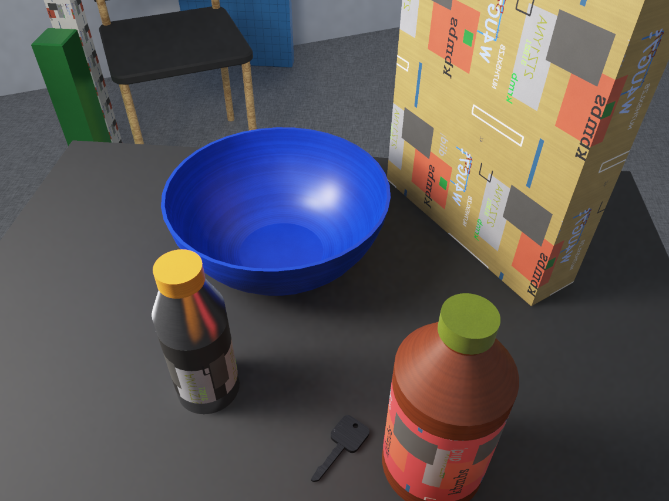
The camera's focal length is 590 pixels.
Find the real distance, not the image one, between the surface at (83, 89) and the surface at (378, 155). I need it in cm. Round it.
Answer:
106 cm
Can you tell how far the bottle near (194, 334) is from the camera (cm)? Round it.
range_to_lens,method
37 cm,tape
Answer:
37 cm
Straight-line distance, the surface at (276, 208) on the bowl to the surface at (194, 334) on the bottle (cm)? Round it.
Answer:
24 cm
